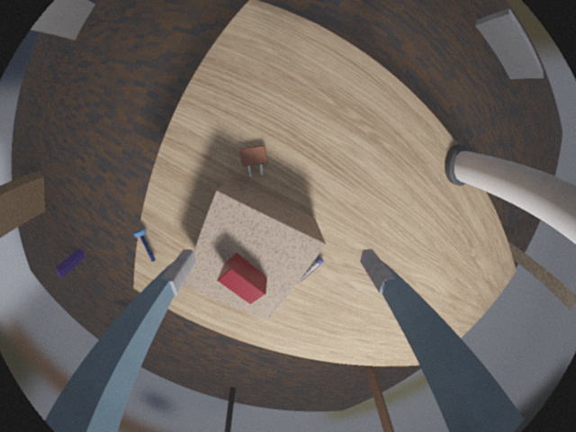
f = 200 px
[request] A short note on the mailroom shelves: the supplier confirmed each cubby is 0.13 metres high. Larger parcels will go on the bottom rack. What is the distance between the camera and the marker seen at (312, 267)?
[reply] Around 0.368 metres.
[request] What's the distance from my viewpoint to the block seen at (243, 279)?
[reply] Close to 0.231 metres.
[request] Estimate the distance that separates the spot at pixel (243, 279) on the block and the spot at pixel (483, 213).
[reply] I'd say 0.622 metres.
